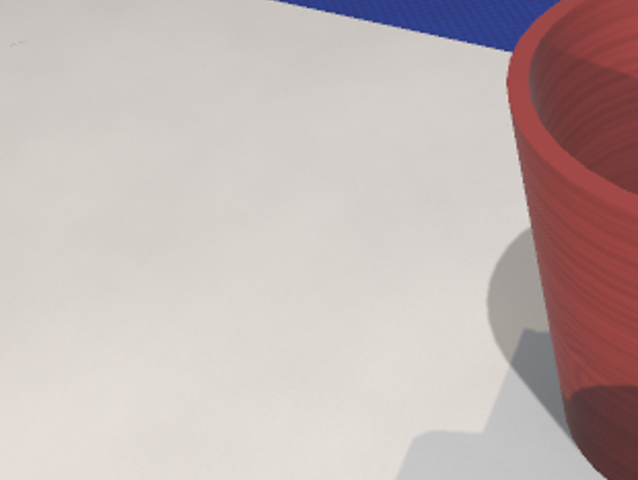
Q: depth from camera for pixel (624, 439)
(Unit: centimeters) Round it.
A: About 13 cm.
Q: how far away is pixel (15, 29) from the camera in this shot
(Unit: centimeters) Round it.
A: About 32 cm.
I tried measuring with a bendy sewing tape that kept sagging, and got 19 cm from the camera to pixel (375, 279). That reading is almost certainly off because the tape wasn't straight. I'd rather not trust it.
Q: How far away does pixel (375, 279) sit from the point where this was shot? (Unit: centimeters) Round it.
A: About 20 cm.
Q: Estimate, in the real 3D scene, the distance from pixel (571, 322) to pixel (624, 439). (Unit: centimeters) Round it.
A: About 3 cm.
